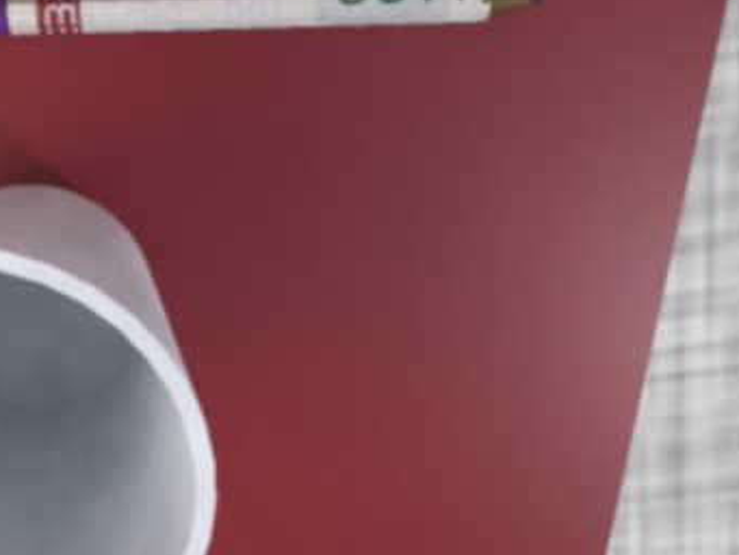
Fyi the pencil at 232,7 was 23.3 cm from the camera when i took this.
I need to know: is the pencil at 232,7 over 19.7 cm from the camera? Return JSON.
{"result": true}
